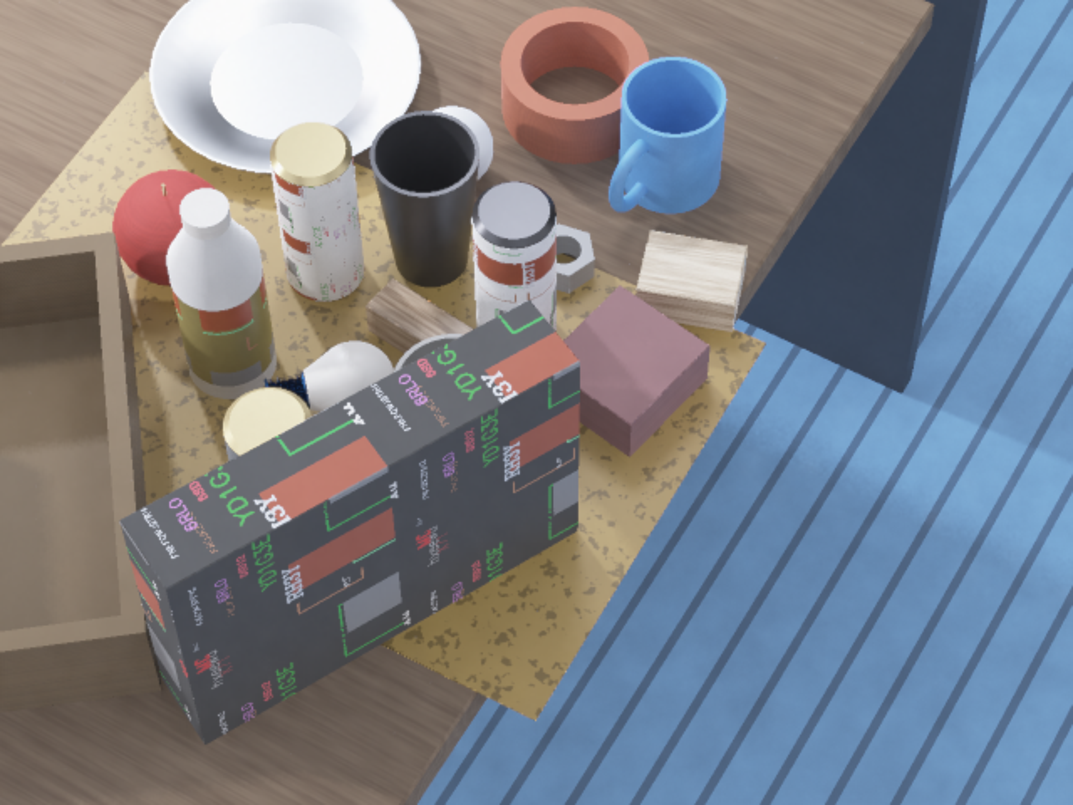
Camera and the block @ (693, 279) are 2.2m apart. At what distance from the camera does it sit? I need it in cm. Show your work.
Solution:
Distance = 220.0 cm, as given
Answer: 220.0 cm
